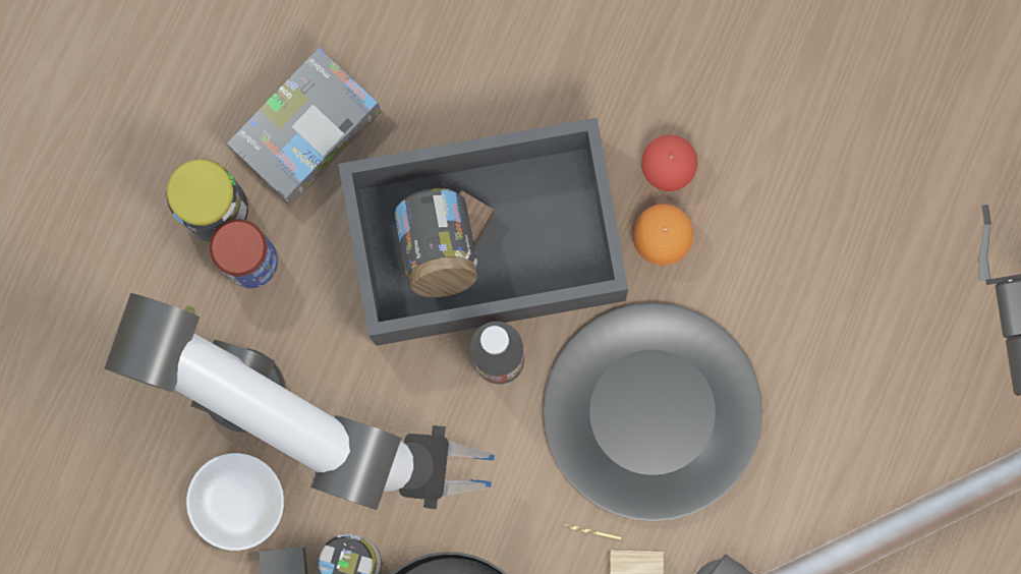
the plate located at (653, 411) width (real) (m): 0.25
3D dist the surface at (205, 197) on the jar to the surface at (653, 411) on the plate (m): 0.58
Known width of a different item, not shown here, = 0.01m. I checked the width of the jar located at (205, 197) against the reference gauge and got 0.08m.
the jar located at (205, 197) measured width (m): 0.08
